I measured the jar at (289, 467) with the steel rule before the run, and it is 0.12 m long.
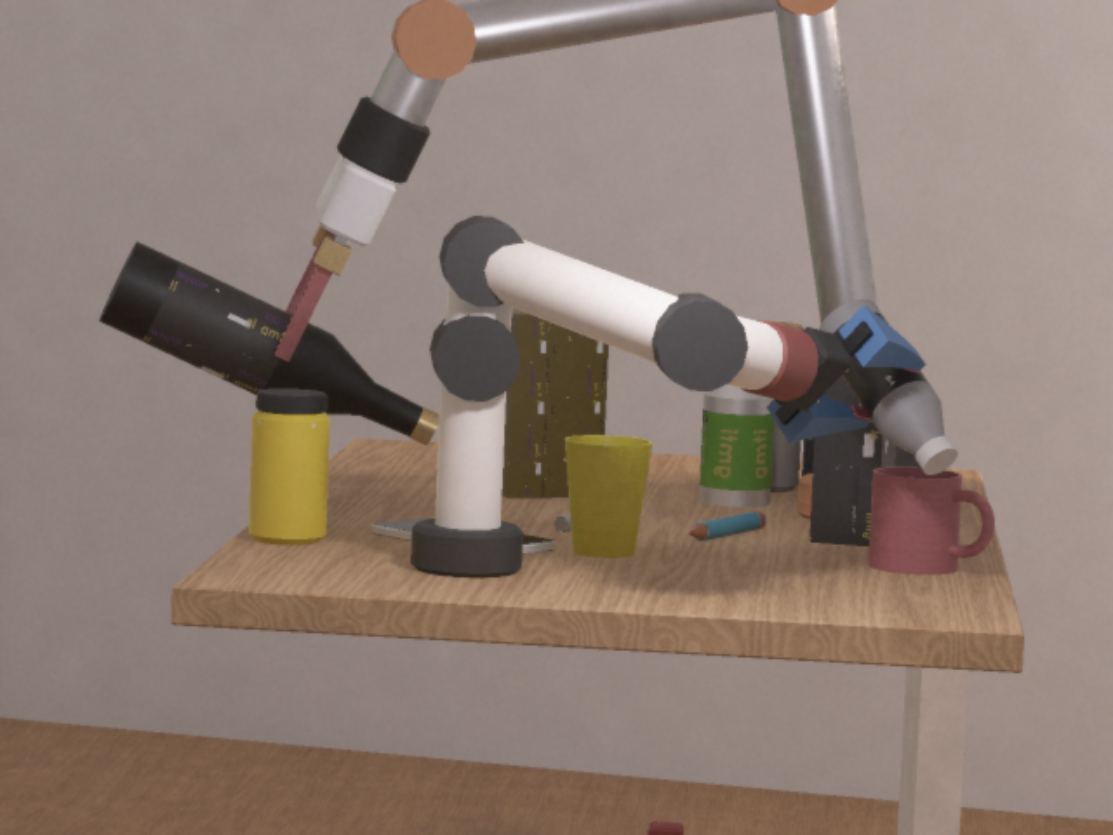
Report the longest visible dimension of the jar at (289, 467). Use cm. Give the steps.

True size ≈ 12.0 cm (given)
No estimate is needed, so the answer is 12.0 cm.
